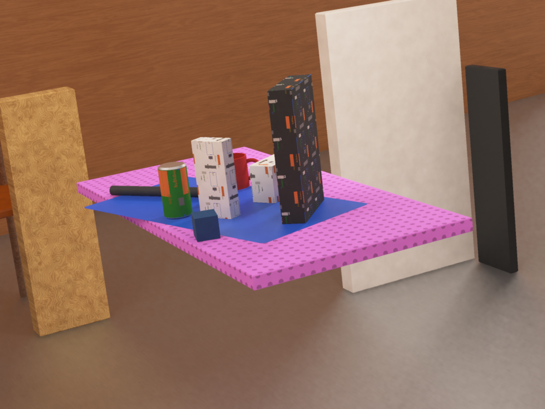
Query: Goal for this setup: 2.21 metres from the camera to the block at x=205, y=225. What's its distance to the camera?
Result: 2.45 metres
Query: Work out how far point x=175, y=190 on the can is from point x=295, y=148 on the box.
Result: 0.33 metres
